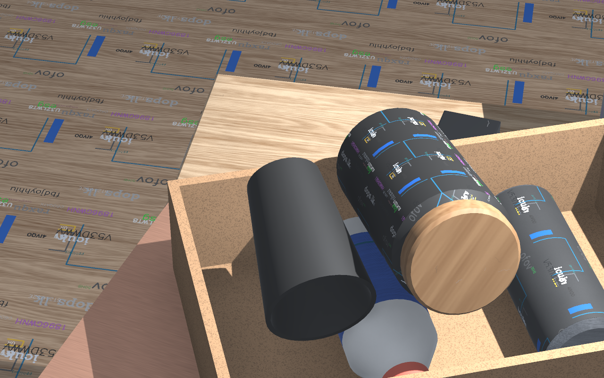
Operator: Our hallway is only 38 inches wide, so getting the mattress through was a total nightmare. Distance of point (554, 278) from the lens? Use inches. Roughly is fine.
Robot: 37 inches.
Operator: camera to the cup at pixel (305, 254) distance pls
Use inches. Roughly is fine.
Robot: 34 inches.
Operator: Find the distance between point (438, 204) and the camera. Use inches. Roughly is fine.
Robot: 33 inches.
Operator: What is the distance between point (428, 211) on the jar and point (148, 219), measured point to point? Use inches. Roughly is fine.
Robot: 50 inches.
